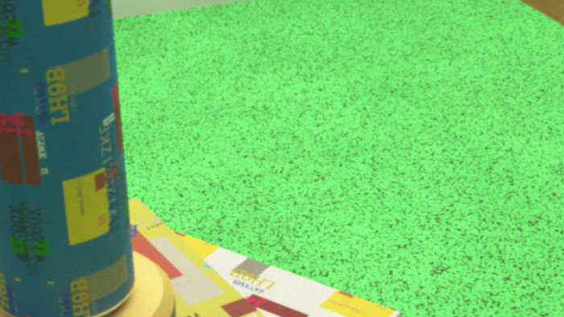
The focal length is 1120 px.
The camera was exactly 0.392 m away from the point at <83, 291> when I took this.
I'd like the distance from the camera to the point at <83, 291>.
0.392 m
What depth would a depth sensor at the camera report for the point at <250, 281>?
approximately 0.512 m
